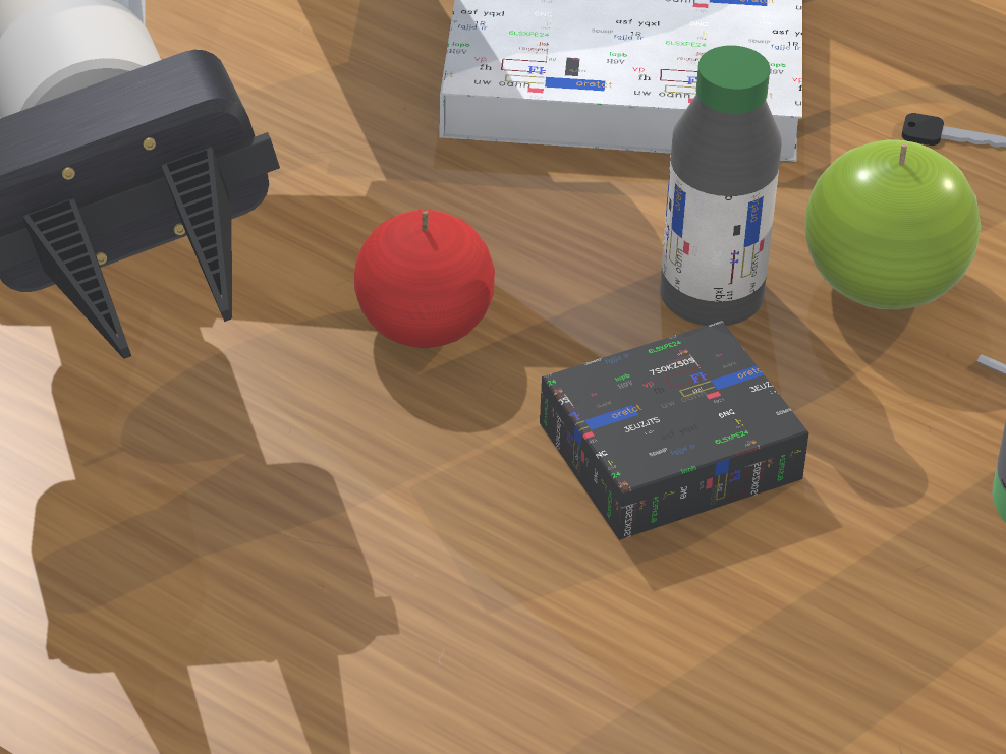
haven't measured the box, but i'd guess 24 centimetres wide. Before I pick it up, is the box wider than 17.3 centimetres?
No.
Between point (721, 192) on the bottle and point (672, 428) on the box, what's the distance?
10.8 centimetres.
